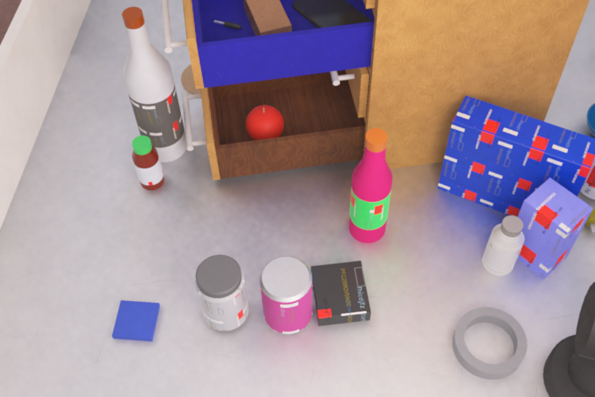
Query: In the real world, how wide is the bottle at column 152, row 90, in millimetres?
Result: 74
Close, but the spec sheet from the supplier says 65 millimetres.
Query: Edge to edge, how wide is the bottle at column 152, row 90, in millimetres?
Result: 65
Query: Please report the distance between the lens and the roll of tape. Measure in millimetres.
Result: 973
